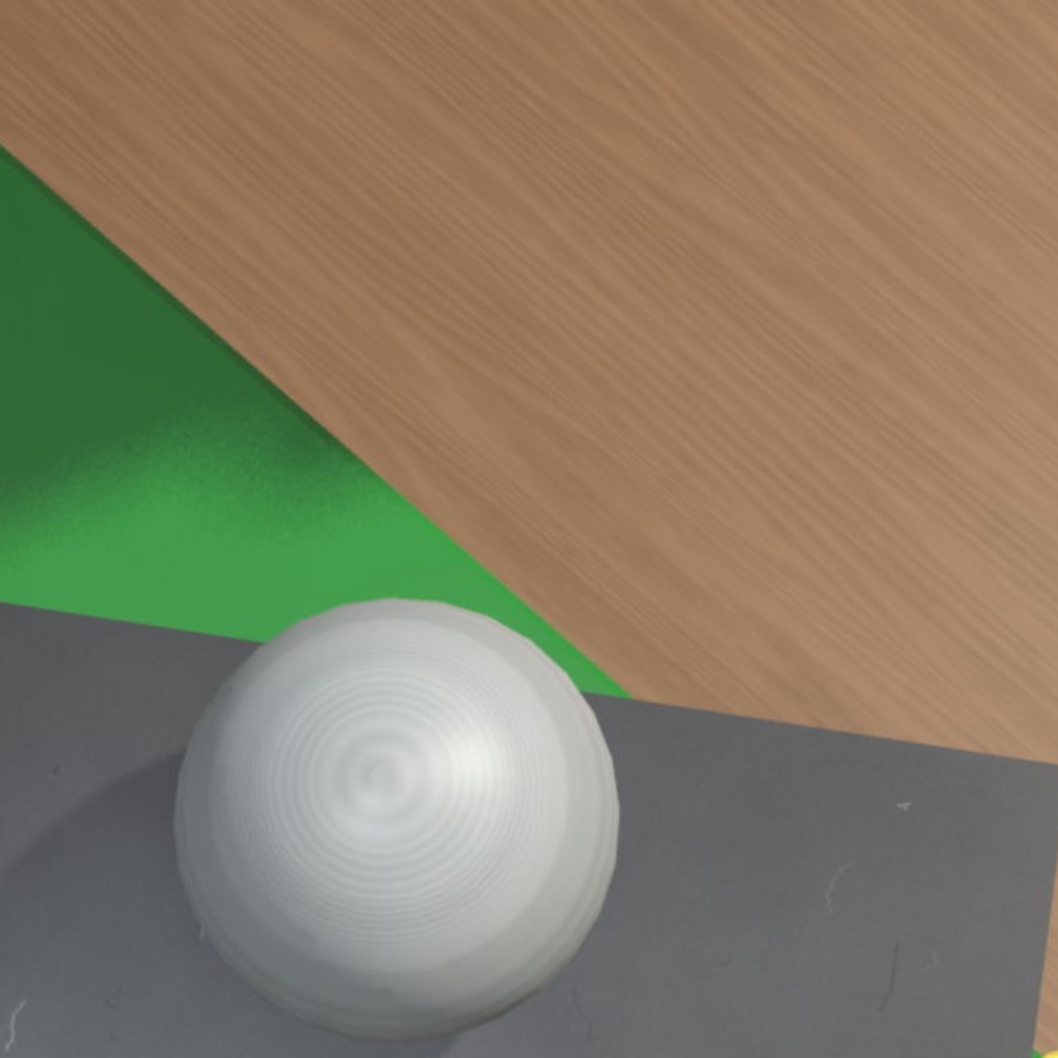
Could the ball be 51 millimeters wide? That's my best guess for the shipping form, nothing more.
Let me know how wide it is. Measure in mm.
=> 65
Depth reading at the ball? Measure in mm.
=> 515
